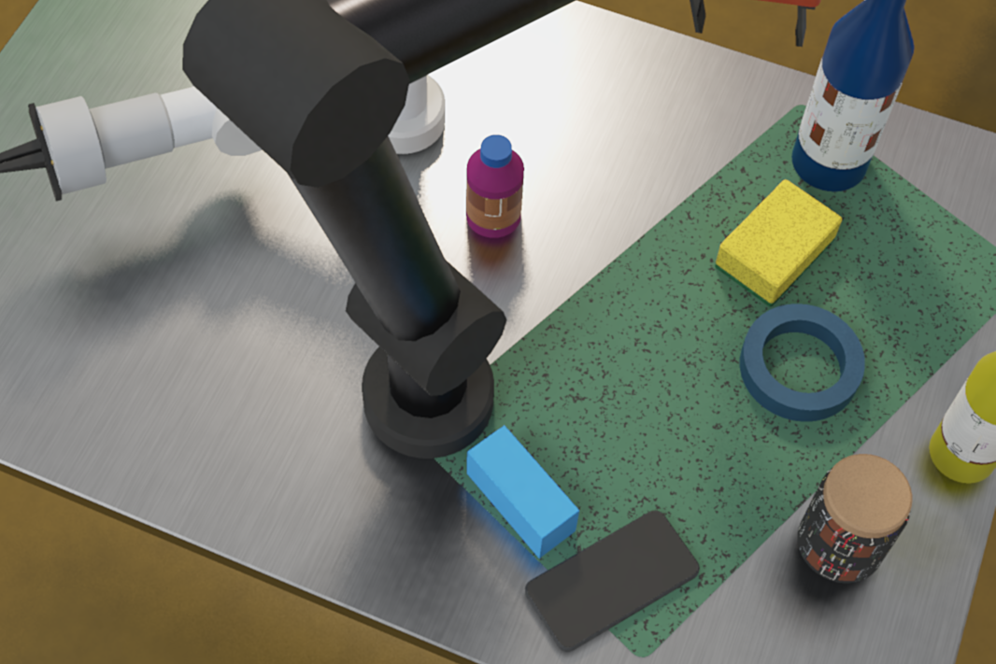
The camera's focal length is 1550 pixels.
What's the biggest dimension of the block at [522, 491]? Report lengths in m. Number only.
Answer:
0.11
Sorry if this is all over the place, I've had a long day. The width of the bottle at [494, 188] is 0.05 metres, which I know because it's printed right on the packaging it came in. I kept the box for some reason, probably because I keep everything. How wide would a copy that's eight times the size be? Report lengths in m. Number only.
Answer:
0.4
